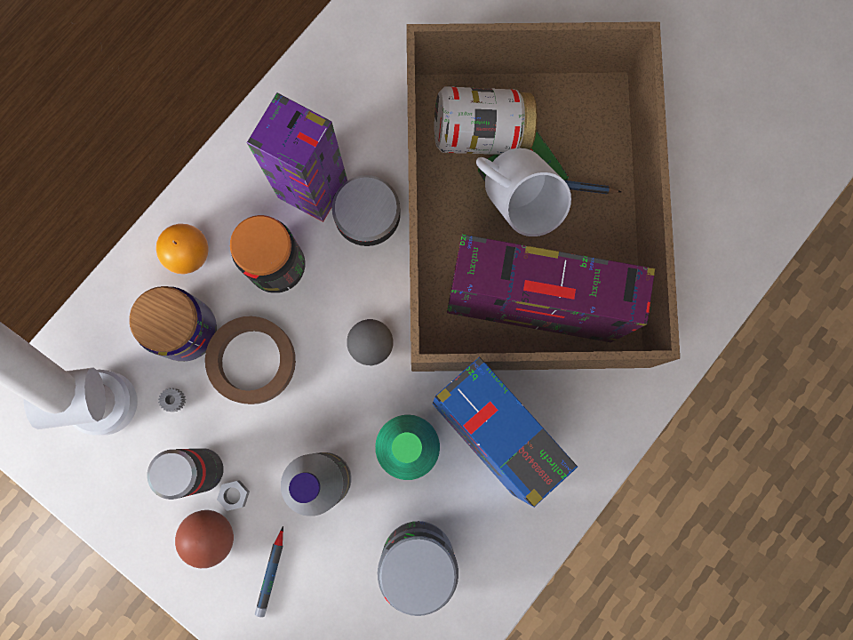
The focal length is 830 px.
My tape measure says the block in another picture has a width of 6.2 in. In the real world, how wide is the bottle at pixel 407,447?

roughly 2.6 in

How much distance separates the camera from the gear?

roughly 40.2 in

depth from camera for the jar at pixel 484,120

roughly 38.3 in

